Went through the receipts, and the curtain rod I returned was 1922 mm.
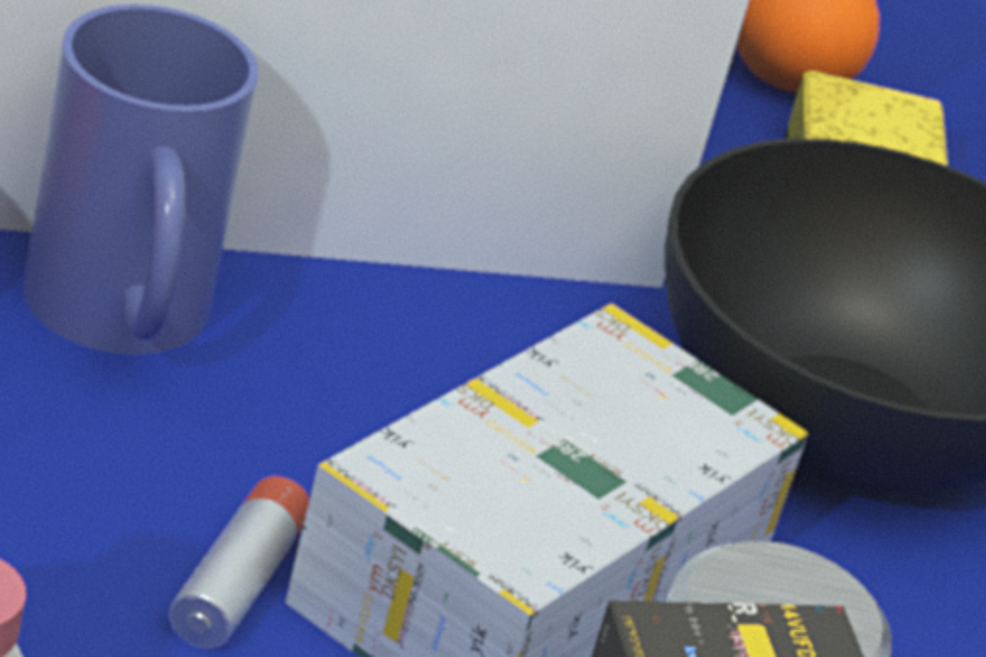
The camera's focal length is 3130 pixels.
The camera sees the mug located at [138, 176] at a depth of 1062 mm.
